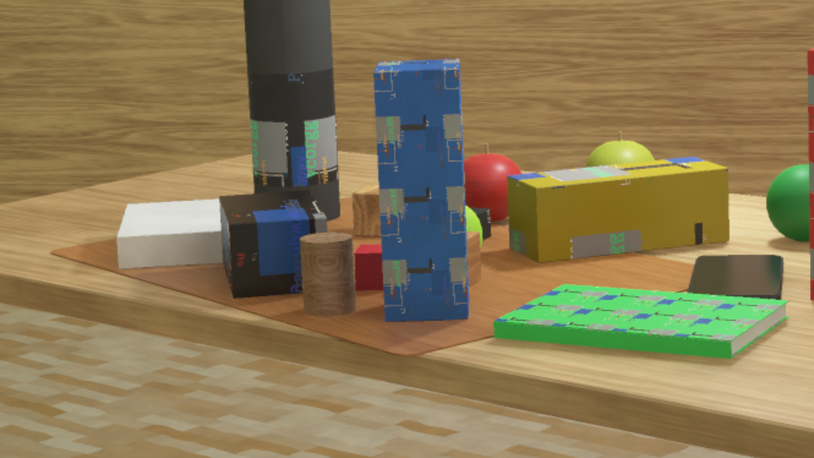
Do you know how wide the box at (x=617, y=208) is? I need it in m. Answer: Roughly 0.08 metres
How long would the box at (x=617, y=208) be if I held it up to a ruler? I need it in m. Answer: Roughly 0.21 metres
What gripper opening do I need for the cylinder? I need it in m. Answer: Roughly 0.04 metres
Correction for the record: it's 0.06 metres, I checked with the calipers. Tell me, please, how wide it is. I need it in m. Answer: 0.06 metres
